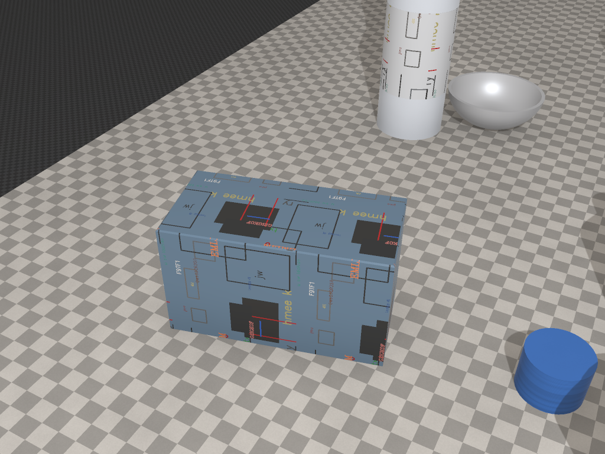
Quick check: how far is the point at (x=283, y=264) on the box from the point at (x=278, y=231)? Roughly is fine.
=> 2 centimetres
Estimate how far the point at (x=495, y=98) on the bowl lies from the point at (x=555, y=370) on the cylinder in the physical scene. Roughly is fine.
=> 37 centimetres
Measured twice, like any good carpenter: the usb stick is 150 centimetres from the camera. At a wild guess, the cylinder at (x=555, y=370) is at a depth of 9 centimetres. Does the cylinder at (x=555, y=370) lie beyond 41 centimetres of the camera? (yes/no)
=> no
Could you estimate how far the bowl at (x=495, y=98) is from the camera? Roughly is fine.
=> 64 centimetres
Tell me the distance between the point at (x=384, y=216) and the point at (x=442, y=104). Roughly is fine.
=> 26 centimetres
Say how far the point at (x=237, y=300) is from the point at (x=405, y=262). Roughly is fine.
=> 14 centimetres
